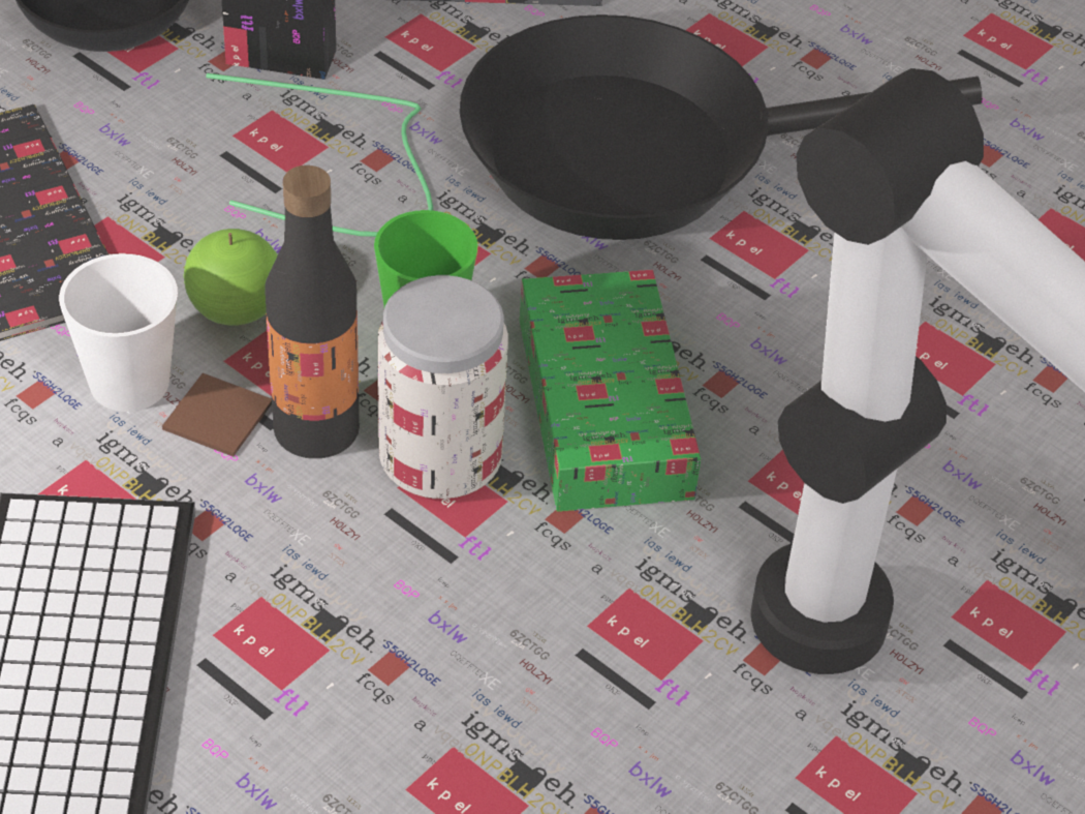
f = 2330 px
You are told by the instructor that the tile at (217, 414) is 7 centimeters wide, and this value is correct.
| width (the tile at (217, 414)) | 7 centimeters. |
